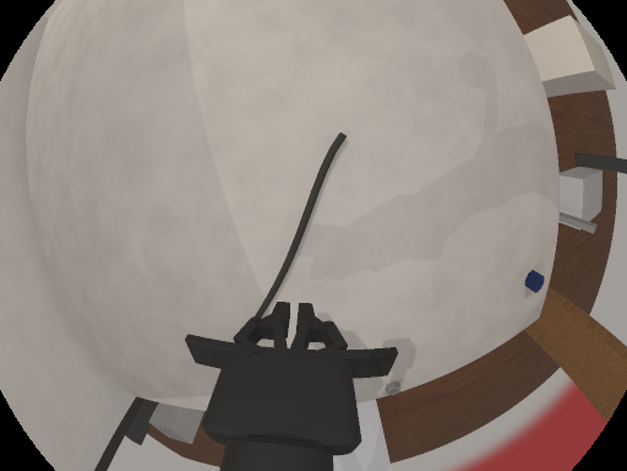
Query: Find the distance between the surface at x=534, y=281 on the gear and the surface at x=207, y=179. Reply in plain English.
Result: Roughly 15.5 in in a straight line.
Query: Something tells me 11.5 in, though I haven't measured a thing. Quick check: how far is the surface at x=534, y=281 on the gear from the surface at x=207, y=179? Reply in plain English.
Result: About 15.5 in, straight-line.
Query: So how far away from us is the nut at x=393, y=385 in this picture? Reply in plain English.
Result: Its depth is about 8.9 in.
